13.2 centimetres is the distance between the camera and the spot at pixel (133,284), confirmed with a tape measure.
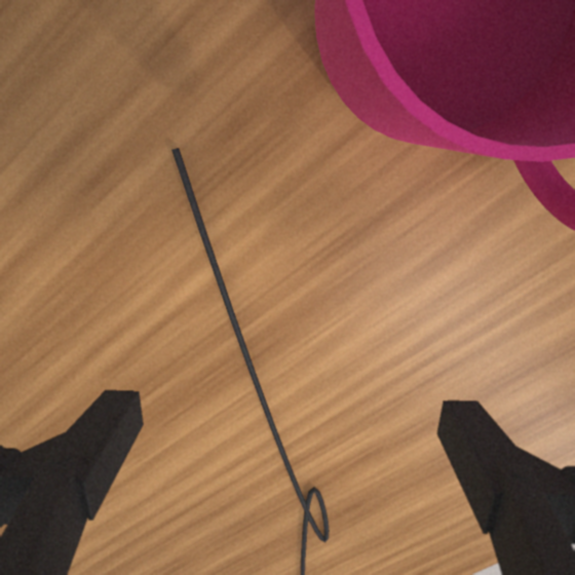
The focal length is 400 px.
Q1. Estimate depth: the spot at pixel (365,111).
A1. 9.3 centimetres.

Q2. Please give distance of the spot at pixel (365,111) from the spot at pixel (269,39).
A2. 3.5 centimetres.

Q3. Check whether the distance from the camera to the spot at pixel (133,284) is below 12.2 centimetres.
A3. Nope.

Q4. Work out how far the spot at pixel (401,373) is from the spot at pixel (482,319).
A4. 3.2 centimetres.

